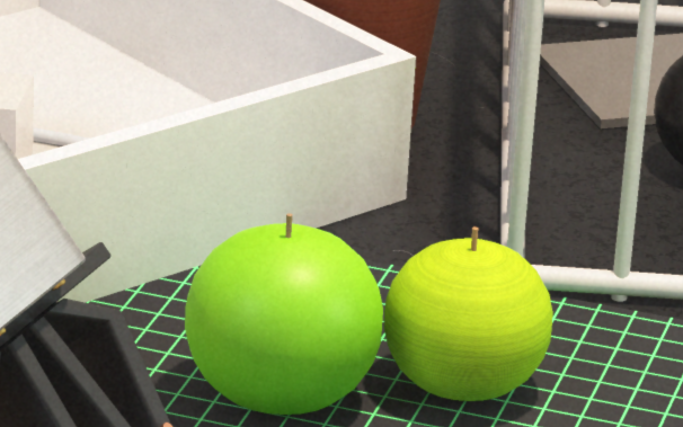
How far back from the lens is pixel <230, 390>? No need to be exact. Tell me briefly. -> Depth: 136 centimetres.
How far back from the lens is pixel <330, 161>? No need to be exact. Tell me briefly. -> Somewhere near 153 centimetres.
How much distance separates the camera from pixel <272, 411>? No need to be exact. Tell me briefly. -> I'd estimate 136 centimetres.
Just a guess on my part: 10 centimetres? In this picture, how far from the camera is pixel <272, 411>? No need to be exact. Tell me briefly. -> Maybe 136 centimetres.
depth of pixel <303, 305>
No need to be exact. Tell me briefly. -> 134 centimetres from the camera.
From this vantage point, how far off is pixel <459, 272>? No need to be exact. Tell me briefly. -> Roughly 137 centimetres from the viewpoint.
